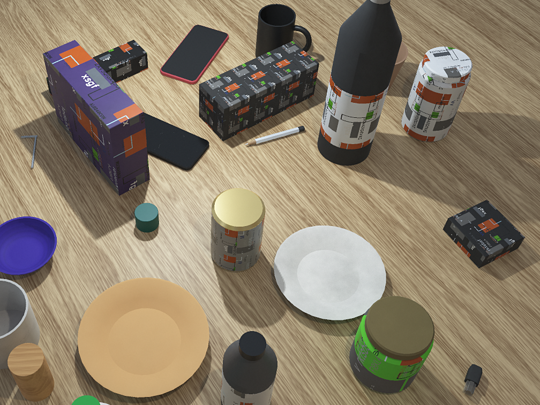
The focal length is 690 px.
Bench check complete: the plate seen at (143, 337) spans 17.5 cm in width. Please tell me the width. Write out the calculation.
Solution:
Real size: about 17.5 cm, as given
Answer: 17.5 cm
